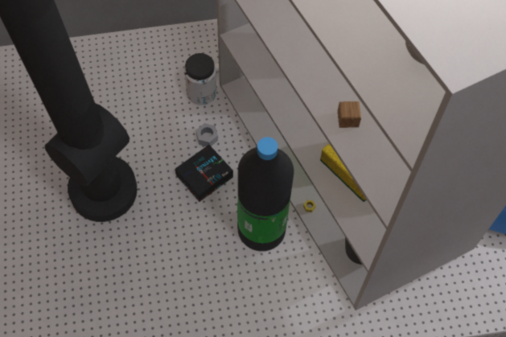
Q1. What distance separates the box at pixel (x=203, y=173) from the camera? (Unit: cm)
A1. 141.3 centimeters

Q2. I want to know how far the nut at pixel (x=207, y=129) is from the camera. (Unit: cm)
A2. 148.4 centimeters

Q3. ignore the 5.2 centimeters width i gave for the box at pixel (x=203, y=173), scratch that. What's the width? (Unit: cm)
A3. 8.5 centimeters

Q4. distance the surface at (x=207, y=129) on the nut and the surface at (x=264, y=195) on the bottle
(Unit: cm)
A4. 34.6 centimeters

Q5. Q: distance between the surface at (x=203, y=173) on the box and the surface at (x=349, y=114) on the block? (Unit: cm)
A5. 41.7 centimeters

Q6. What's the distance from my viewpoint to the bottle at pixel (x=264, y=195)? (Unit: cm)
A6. 116.4 centimeters

